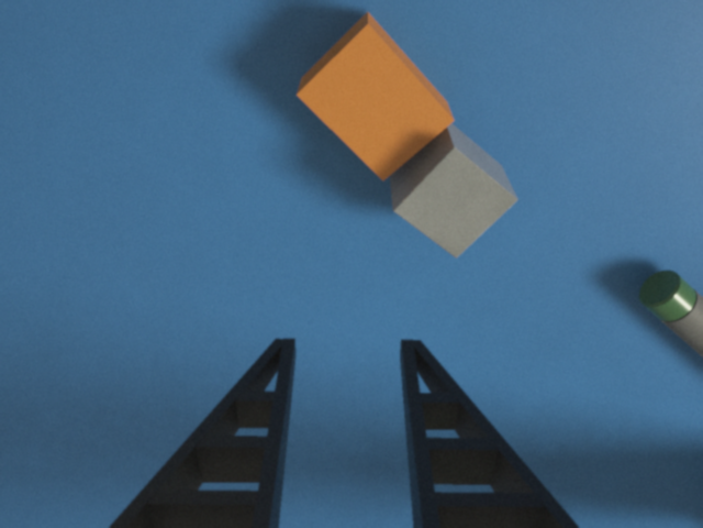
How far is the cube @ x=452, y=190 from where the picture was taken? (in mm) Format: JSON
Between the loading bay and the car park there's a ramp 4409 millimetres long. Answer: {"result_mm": 217}
